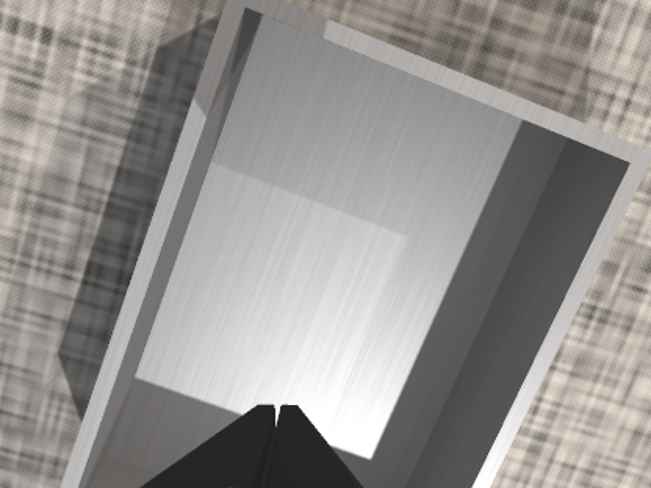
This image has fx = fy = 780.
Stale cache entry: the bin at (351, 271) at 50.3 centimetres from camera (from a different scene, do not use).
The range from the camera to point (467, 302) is 23.4 centimetres.
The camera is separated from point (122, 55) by 21.9 centimetres.
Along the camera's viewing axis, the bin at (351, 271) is 23.2 centimetres out.
